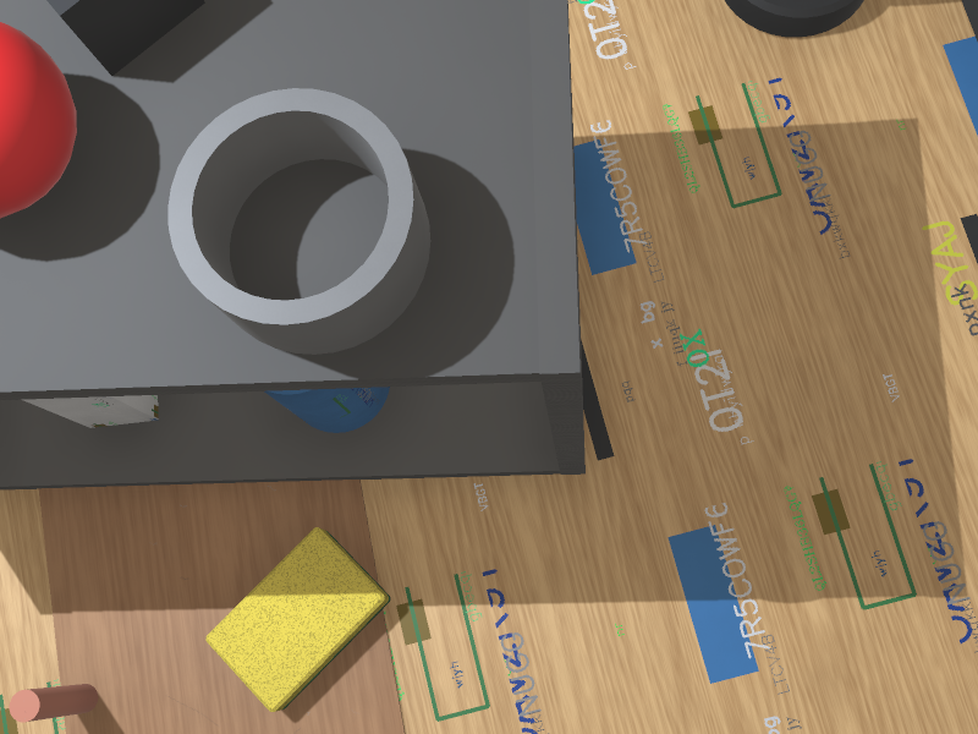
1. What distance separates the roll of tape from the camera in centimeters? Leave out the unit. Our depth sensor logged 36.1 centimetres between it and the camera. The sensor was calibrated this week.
36.1
